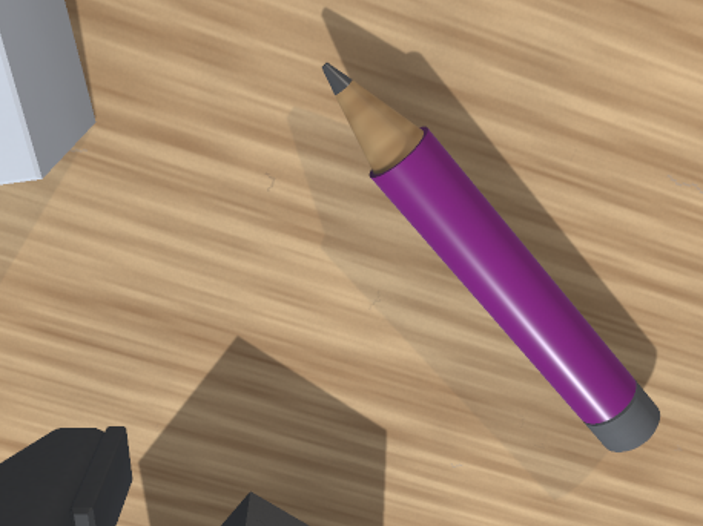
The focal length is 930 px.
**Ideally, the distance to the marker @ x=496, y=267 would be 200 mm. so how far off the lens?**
228 mm

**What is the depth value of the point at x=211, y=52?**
225 mm

